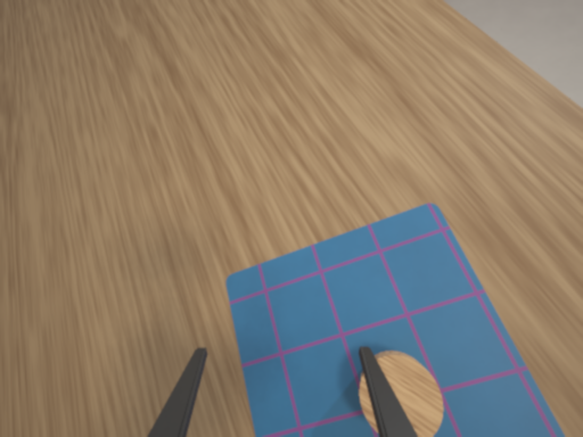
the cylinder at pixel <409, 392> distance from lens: 7.1 in
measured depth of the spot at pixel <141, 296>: 11.1 in
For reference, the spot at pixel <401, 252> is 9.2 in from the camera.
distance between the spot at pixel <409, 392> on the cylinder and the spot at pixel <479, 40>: 12.8 in
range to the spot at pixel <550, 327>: 7.6 in
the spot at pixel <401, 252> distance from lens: 9.2 in
